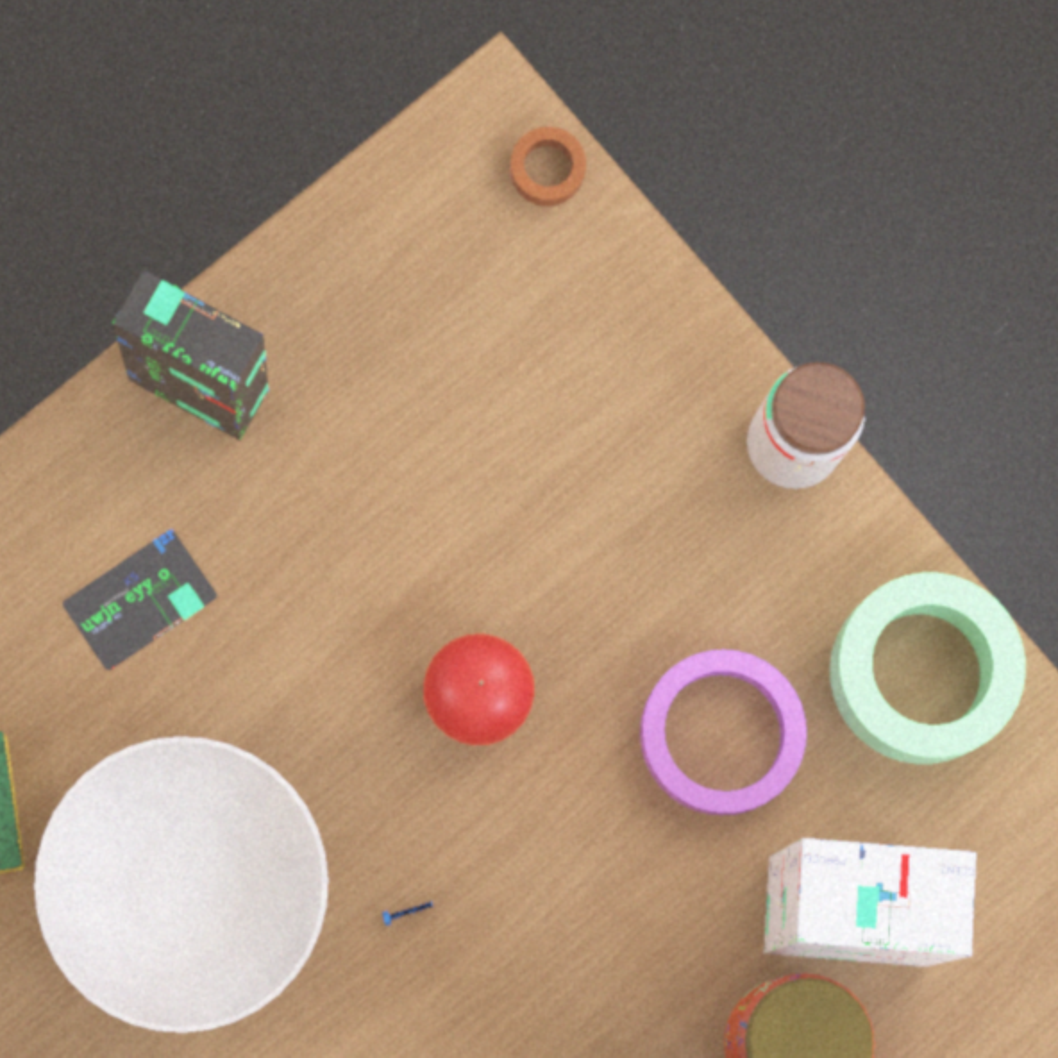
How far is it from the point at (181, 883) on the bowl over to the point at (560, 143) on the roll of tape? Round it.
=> About 54cm
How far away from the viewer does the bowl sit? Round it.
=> About 235cm
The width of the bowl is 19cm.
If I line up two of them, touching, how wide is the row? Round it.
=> 38cm
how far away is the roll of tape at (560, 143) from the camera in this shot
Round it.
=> About 258cm
